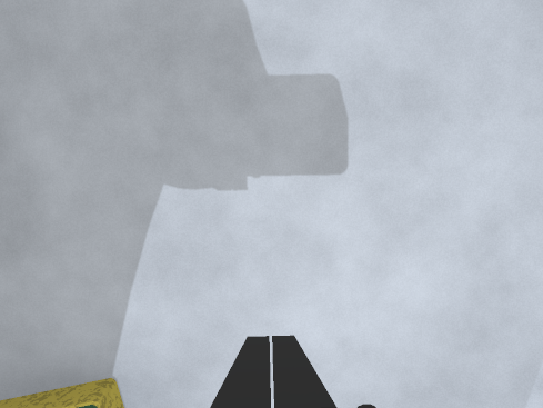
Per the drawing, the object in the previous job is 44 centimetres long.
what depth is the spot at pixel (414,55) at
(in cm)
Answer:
~23.4 centimetres
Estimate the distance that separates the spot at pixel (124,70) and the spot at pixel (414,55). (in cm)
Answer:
~14.1 centimetres
